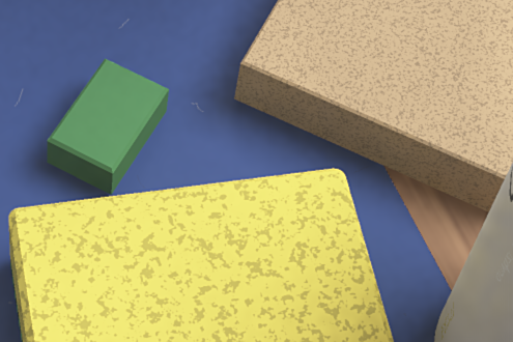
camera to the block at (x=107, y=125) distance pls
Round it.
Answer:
48 cm
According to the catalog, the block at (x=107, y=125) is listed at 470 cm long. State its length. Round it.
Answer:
Roughly 4 cm. The 470 cm figure must have the wrong number or unit.
